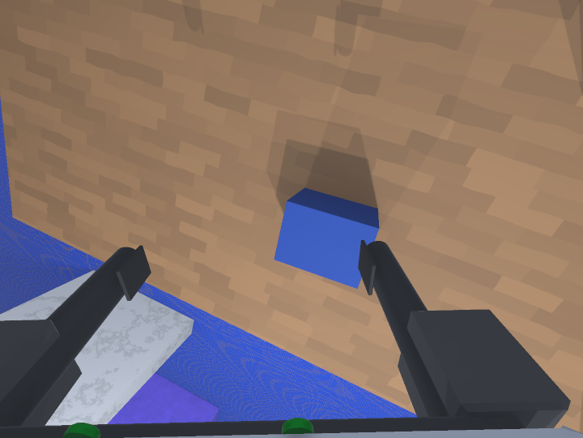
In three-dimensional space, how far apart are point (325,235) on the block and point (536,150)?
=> 16.7 centimeters
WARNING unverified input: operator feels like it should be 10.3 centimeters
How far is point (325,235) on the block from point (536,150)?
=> 16.7 centimeters
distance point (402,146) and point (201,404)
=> 205.2 centimeters
